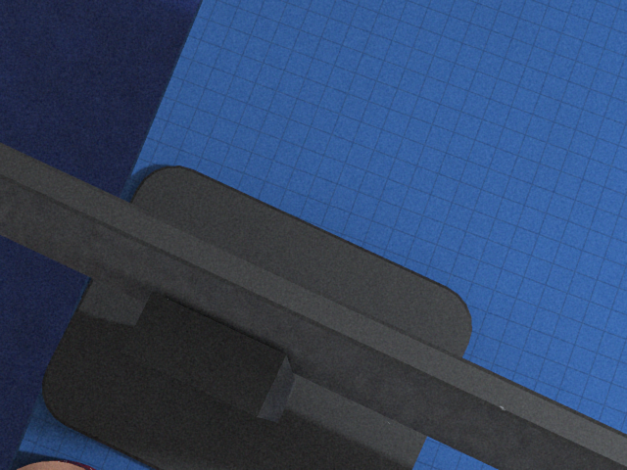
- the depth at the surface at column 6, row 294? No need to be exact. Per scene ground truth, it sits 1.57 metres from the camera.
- 1.57 metres
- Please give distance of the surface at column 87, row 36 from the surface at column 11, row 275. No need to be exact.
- 0.34 metres
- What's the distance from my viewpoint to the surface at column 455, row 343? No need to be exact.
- 0.71 metres
